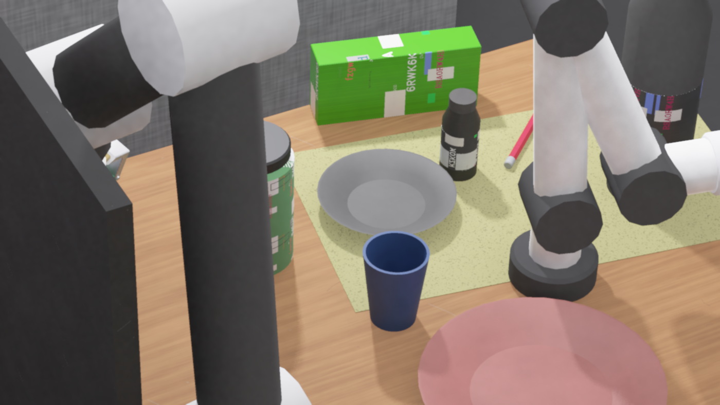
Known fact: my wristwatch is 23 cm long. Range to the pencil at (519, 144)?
Roughly 247 cm.
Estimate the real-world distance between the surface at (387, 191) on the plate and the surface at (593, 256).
Roughly 26 cm.
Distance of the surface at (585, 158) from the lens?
Roughly 219 cm.
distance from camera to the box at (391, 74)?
Roughly 248 cm.
